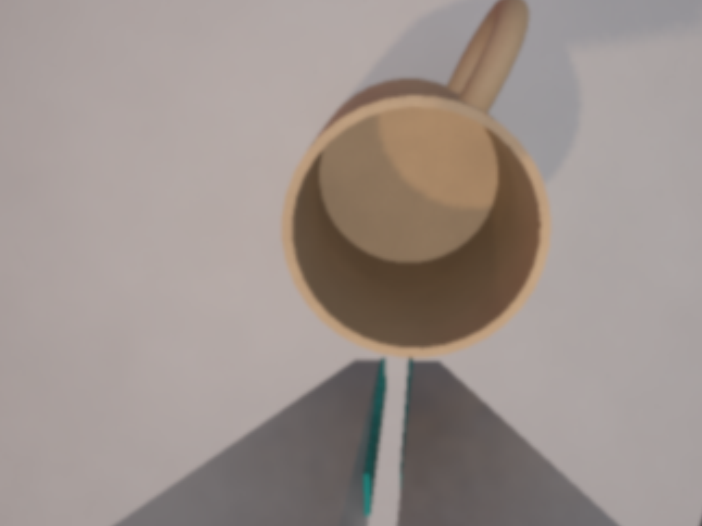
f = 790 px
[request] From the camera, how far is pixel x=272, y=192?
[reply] 0.322 metres
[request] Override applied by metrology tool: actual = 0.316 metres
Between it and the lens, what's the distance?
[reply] 0.316 metres
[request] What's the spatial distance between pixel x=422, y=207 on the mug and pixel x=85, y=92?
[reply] 0.136 metres
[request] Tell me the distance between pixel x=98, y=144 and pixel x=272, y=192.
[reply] 0.069 metres
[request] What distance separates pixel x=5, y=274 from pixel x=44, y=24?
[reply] 0.1 metres
